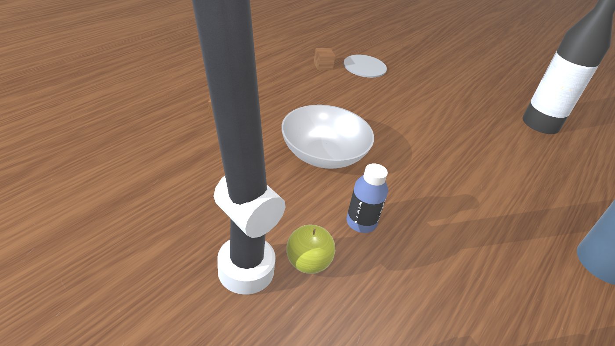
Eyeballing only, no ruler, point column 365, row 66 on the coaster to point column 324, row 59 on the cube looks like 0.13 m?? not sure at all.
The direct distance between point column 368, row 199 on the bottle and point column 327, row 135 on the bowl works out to 0.23 m.
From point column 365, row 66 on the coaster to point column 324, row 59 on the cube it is 0.11 m.
